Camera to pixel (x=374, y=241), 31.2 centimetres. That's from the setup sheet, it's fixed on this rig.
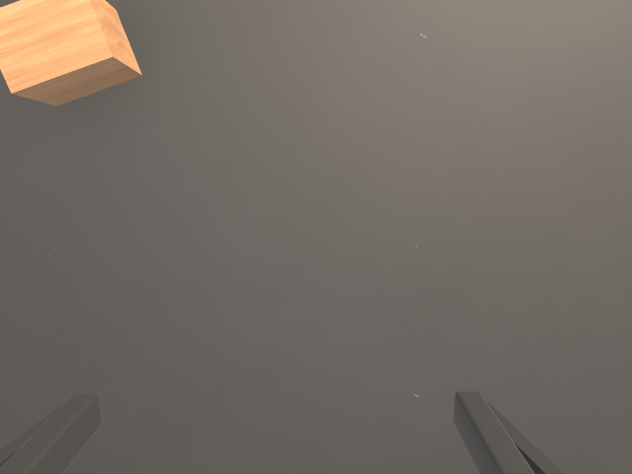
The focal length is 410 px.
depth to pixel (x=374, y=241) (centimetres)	31.2
